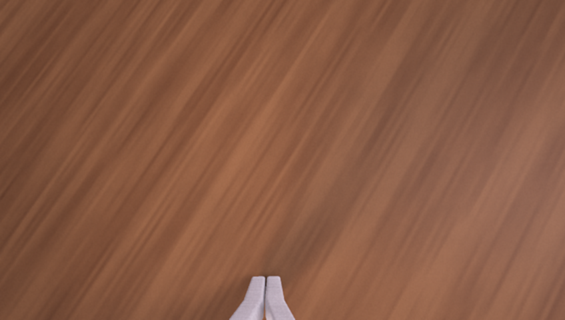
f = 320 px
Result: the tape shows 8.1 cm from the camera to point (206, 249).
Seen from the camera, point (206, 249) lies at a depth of 8.1 cm.
